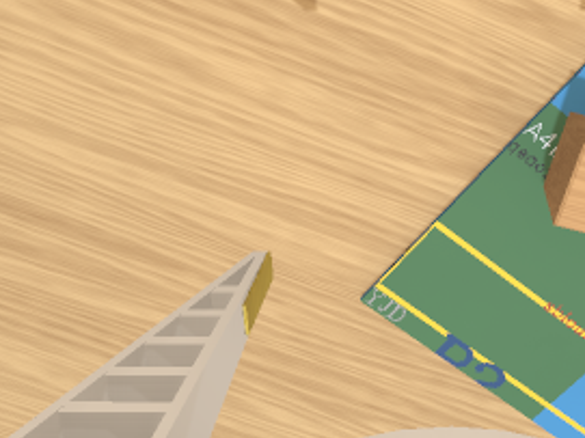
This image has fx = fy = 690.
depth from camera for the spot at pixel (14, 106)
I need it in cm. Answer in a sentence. That's 29.7 centimeters.
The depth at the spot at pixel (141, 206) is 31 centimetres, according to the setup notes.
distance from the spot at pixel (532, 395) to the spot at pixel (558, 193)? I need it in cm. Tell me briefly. 11.7 centimeters
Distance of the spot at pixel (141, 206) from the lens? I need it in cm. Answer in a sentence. That's 31 centimeters.
